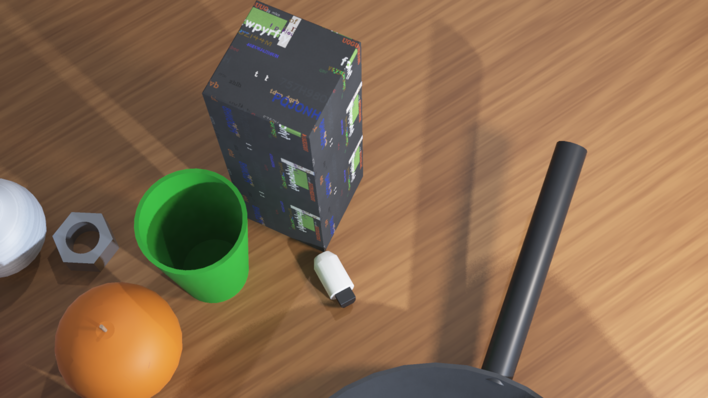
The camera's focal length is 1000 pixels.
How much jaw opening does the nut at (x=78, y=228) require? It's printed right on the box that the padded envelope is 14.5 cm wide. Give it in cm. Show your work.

Distance ≈ 72.6 cm
Opposite edges: (60, 253), (111, 230)
Span in pixels = √((111 - 60)² + (253 - 230)²) = 56 px
Real span = distance · span in pixels / focal length = 72.6 · 56 / 1000 = 4.1 cm
